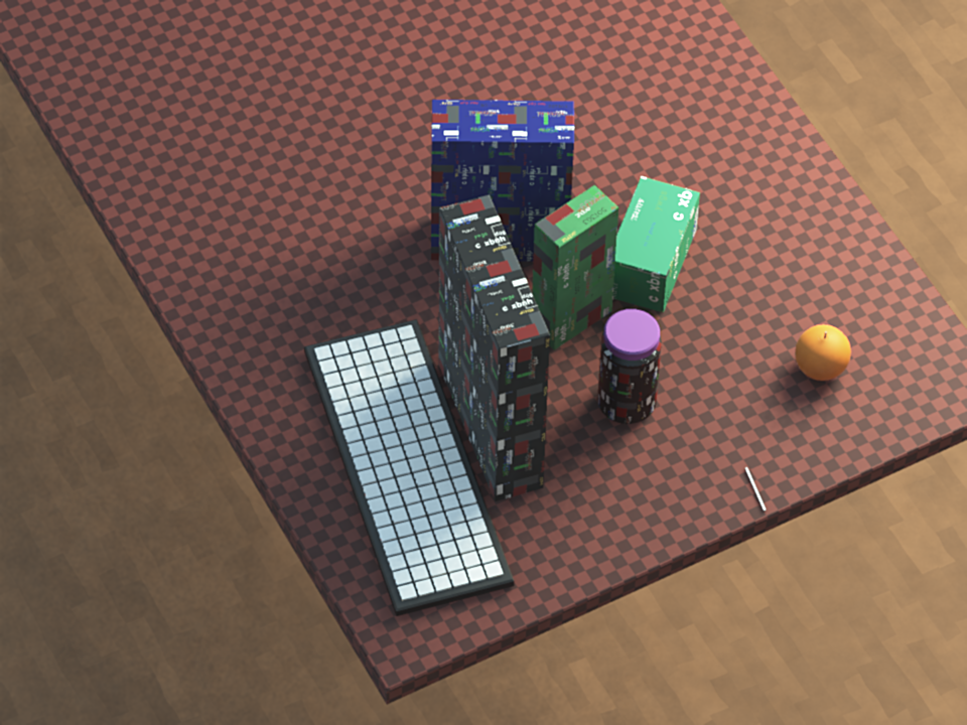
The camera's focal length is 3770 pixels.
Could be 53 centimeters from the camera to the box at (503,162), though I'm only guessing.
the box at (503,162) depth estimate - 410 centimeters.
